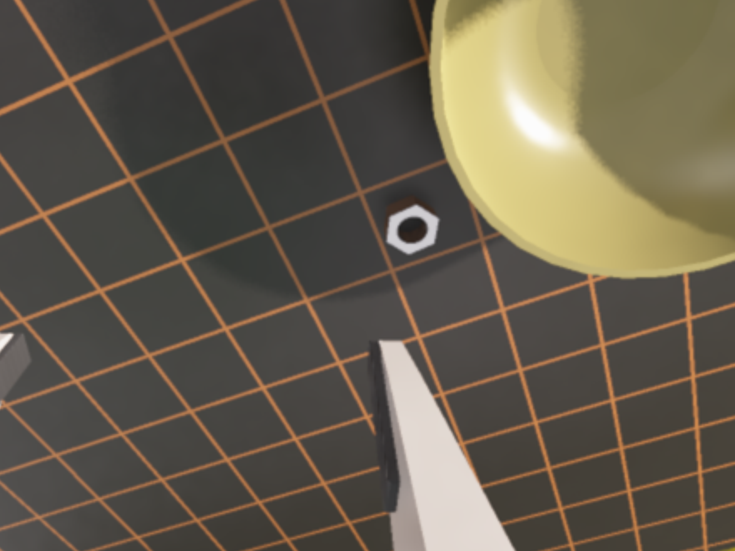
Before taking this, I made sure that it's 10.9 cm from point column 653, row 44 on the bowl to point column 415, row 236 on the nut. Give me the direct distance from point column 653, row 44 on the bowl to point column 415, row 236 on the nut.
10.9 cm
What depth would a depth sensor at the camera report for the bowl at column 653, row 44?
18.6 cm
